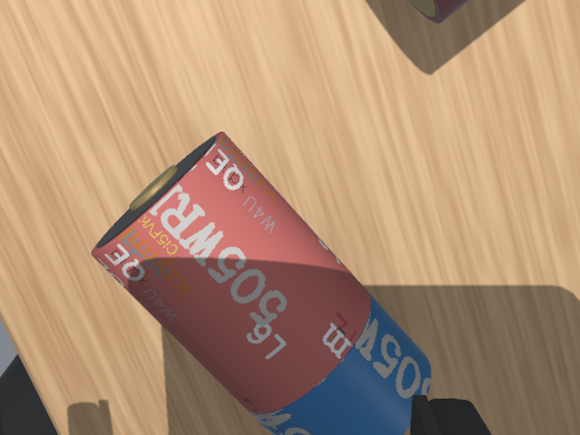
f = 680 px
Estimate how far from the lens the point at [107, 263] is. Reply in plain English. 11.7 centimeters or so.
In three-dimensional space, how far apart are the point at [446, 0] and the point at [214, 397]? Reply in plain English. Just about 10 centimeters.
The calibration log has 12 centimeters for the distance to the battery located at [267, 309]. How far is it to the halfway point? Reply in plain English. That would be 6 centimeters.
